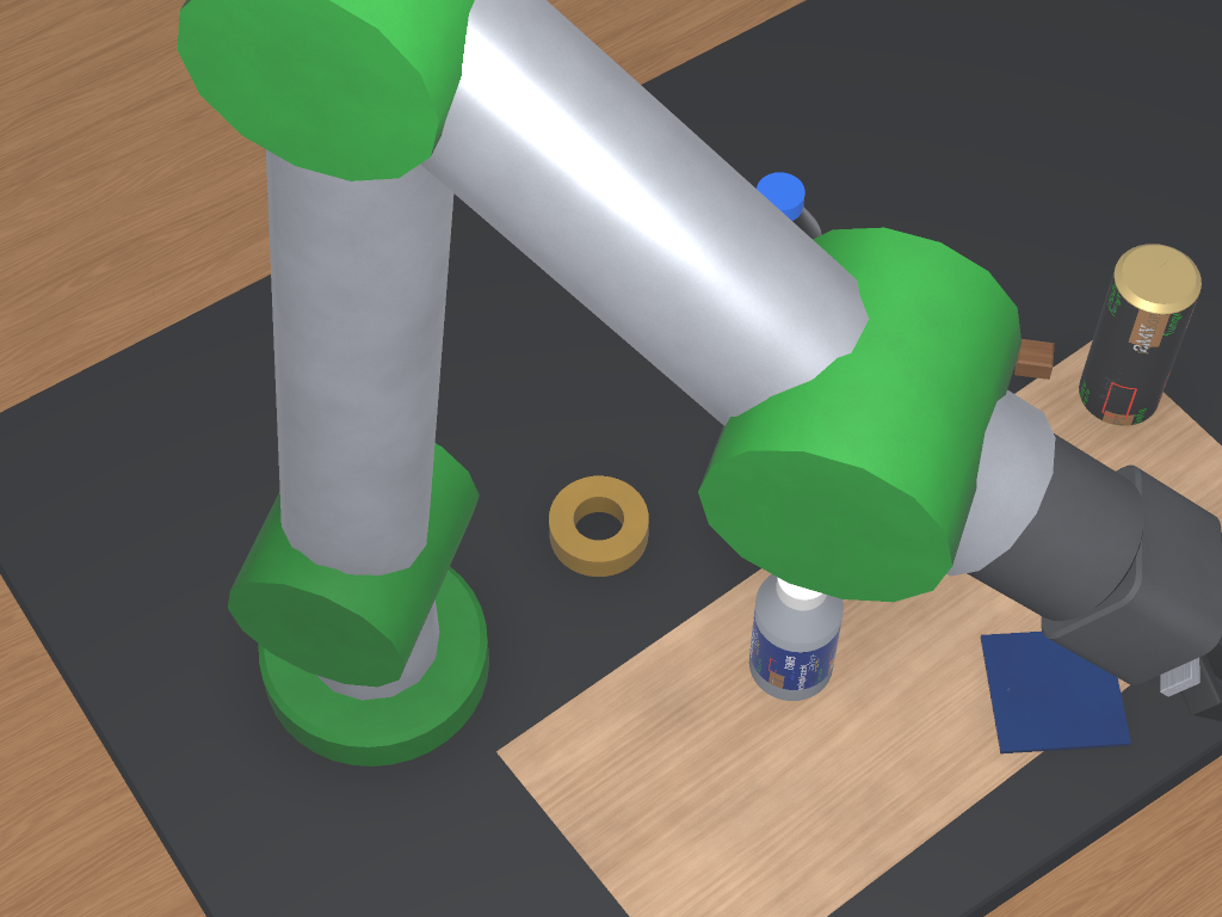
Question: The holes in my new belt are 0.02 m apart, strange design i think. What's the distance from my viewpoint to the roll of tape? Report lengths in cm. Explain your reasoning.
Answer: Real span ≈ 6.2 cm
Endpoints: (549, 526), (648, 526)
Span in the image = 648 - 549 = 99 px
Focal length ≈ 2280 px
Depth = focal length × real span / span in the image = 2280 × 6.2 / 99 = 142.8 cm
